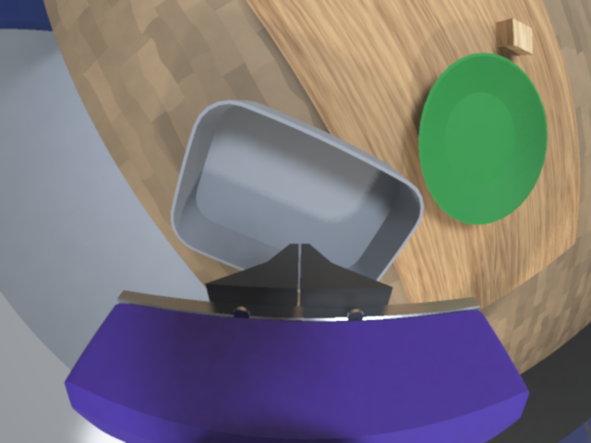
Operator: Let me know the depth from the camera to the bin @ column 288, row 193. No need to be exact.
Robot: 23 cm.
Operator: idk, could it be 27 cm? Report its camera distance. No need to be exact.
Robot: 23 cm.
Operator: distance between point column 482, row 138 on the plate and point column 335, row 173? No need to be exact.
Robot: 15 cm.
